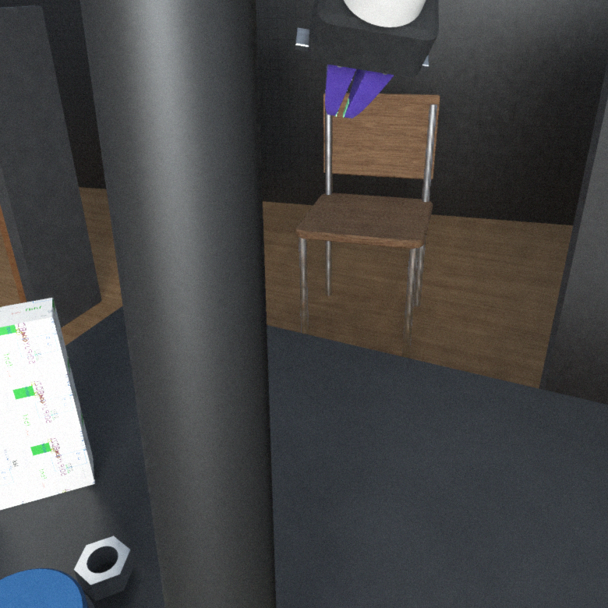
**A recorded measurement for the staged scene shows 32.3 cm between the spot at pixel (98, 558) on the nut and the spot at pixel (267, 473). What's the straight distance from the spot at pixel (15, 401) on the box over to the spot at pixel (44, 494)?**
9.7 cm

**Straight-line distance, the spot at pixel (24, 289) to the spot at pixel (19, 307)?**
159.6 cm

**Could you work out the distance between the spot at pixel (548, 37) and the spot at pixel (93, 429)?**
249.4 cm

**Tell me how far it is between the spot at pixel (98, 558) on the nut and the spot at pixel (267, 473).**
32.3 cm

